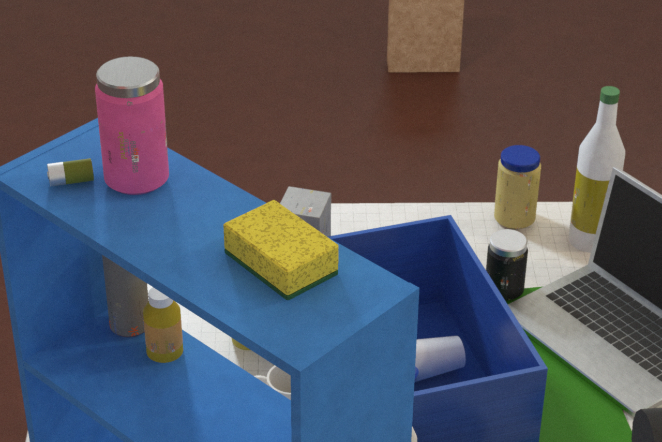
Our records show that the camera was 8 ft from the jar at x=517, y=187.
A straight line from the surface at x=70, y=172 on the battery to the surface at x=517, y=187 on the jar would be 3 ft long.
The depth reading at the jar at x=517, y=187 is 8 ft.
